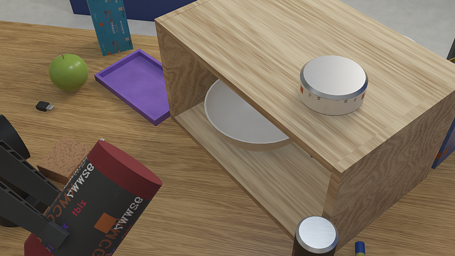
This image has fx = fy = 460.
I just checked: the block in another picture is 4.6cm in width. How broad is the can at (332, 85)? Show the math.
Distance ~ 57.3 cm
Opposite edges: (299, 81), (366, 89)
Span in the image = sqrt((366 - 299)**2 + (89 - 81)**2) = 67 px
Actual span = distance * span in the image / focal length = 57.3 * 67 / 460 = 8.3 cm
